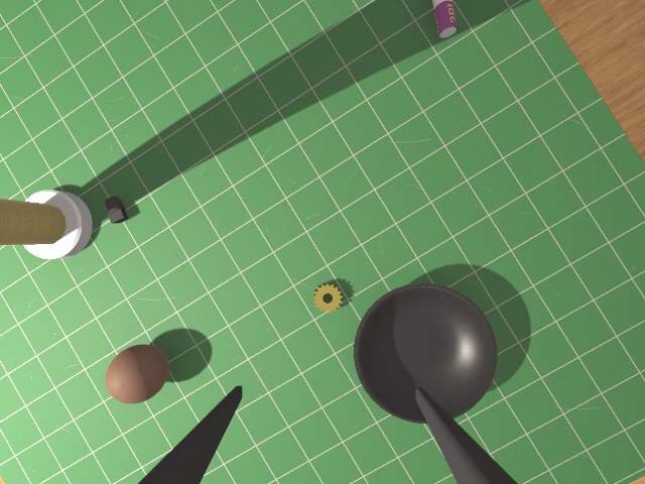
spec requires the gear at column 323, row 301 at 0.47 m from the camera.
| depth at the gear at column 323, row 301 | 0.39 m |
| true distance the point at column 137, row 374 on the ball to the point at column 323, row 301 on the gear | 0.22 m |
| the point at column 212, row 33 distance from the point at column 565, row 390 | 0.63 m |
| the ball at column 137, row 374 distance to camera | 0.36 m |
